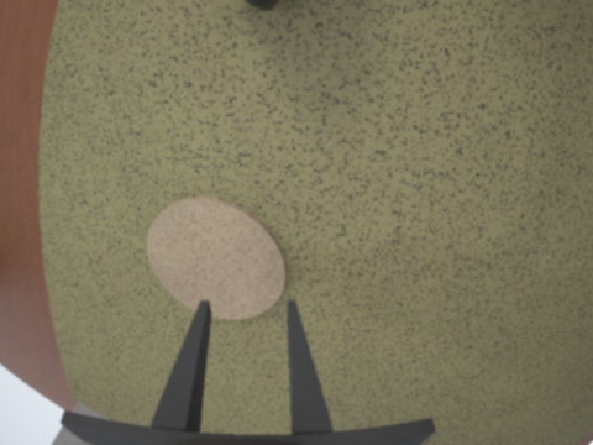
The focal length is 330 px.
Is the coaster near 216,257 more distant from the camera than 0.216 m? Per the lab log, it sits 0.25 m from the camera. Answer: Yes.
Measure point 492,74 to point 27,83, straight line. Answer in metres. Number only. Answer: 2.168
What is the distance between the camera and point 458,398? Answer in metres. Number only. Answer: 0.318
